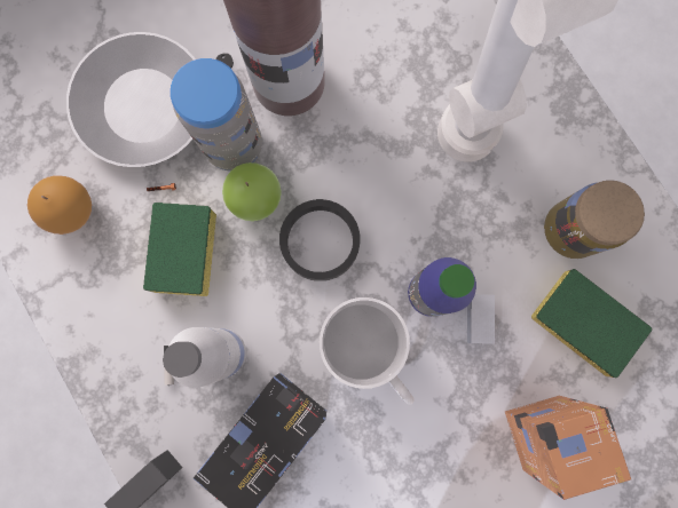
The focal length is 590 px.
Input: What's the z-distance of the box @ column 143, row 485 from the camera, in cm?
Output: That's 59.1 cm.
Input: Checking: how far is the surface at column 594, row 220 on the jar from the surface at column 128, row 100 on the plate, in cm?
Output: The distance is about 54.6 cm.
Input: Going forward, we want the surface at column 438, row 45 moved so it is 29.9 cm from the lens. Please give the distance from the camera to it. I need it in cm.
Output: It's roughly 72.2 cm from the lens.
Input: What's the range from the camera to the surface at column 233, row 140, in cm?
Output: Approximately 60 cm.
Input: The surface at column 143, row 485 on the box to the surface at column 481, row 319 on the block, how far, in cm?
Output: roughly 39.7 cm
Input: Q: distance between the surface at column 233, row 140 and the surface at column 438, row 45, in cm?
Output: approx 29.6 cm
